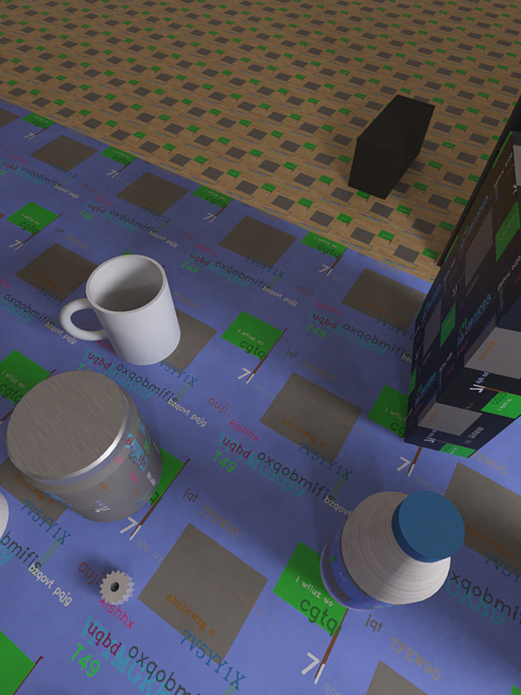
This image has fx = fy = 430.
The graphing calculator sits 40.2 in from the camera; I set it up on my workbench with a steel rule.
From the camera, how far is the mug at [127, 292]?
Approx. 18.3 in.

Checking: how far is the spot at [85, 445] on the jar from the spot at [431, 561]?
Approx. 8.6 in.

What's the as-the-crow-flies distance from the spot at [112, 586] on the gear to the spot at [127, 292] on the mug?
Approx. 11 in.

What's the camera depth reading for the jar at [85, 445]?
Approx. 11.3 in.

